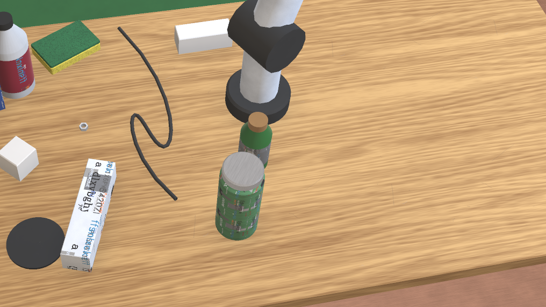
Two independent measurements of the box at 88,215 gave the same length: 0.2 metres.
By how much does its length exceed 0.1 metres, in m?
0.1 metres
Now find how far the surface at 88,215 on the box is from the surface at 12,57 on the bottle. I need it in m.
0.3 metres
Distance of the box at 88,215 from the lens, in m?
1.4 metres
